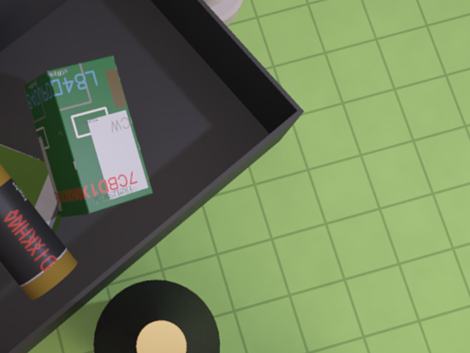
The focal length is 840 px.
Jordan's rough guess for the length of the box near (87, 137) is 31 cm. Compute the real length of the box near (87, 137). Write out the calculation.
Distance from the camera ≈ 70.3 cm
Edge pixels: (66, 66), (107, 207)
Apparent size = √((107 - 66)² + (207 - 66)²) = 147 px
Actual size = distance from the camera · apparent size / focal length = 70.3 · 147 / 840 = 12.3 cm
